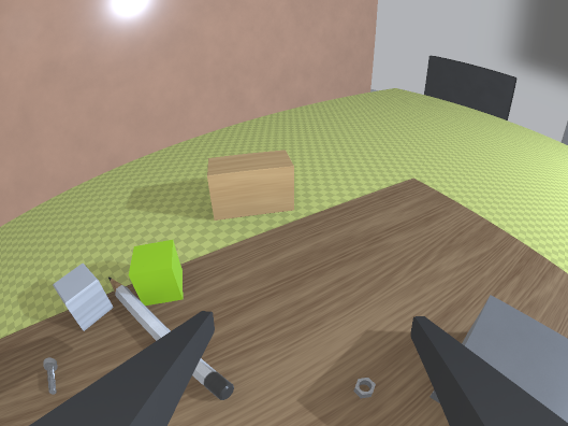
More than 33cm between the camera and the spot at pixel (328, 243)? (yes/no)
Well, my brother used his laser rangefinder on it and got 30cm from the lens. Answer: no
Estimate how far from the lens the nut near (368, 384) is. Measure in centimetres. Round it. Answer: ~17cm
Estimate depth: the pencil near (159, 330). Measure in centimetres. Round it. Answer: ~20cm
